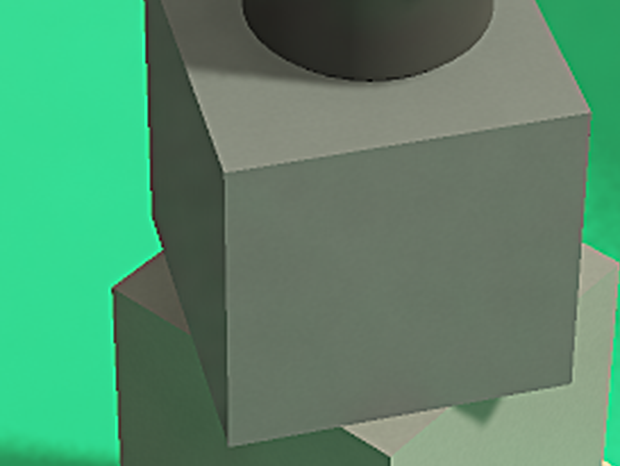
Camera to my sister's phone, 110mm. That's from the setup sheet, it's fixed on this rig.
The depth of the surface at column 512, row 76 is 390mm.
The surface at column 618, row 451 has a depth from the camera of 507mm.
